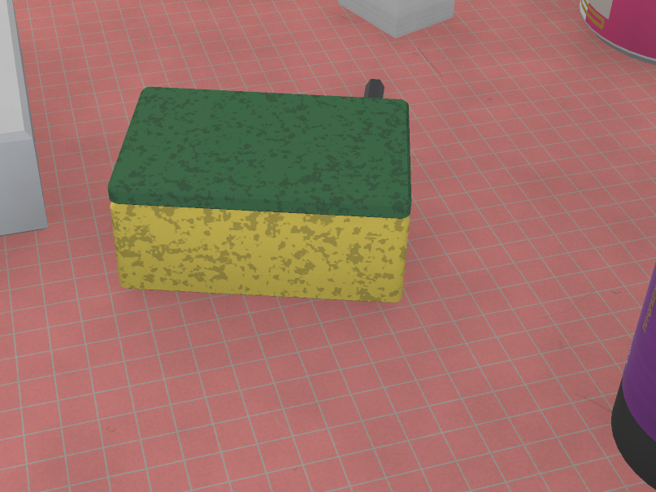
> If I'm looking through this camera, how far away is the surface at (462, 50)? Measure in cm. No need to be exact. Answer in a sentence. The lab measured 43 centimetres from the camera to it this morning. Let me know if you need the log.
Seen from the camera, the surface at (462, 50) lies at a depth of 43 centimetres.
